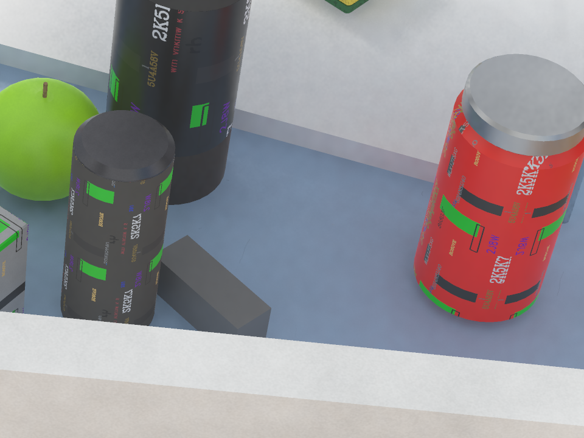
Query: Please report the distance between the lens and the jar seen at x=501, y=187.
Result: About 107.2 centimeters from the camera.
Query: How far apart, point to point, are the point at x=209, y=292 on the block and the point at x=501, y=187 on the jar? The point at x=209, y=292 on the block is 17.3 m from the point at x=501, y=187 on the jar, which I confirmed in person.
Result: About 17.3 centimeters, going by the photo. Is 17.3 m a typo?
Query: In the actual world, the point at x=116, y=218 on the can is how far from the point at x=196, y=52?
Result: Around 12.4 centimeters.
